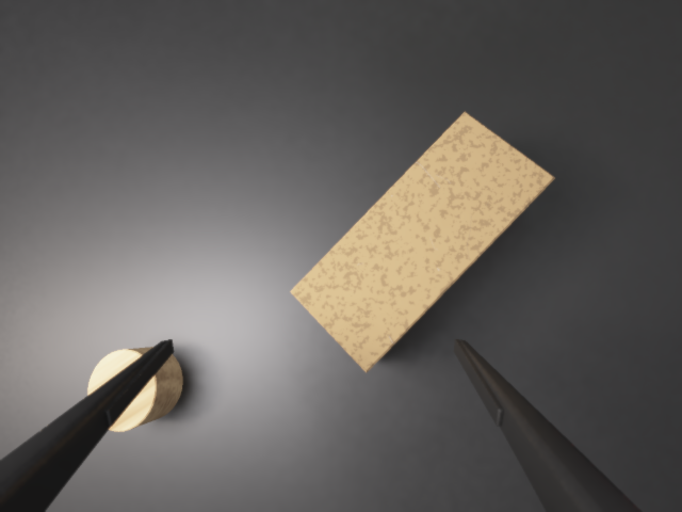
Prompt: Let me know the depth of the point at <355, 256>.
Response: approx. 17cm

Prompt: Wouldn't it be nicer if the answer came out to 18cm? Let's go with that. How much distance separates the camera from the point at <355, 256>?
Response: approx. 17cm

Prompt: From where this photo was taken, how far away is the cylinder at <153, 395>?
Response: approx. 19cm

